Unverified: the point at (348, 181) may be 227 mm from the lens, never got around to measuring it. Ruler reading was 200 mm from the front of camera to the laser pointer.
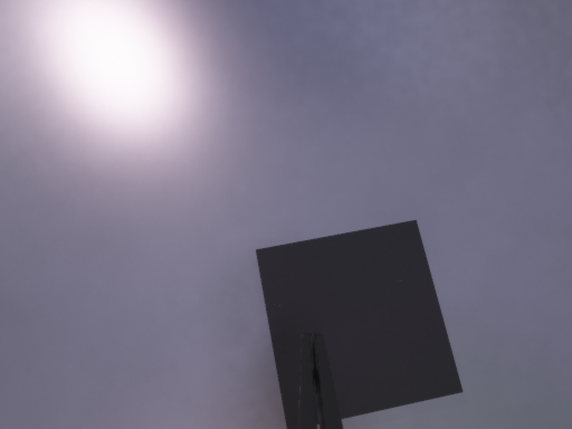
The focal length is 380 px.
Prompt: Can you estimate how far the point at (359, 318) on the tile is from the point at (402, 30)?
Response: approximately 185 mm

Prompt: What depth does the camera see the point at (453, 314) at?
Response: approximately 206 mm

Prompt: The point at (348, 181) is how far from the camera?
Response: approximately 221 mm

